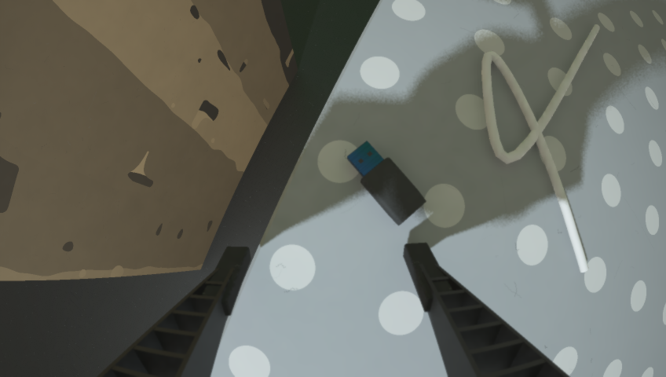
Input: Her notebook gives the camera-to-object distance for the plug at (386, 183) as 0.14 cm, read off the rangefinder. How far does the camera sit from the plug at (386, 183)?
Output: 0.14 cm can't be right. It looks like about 13.2 cm.
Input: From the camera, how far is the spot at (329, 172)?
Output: 14.1 cm
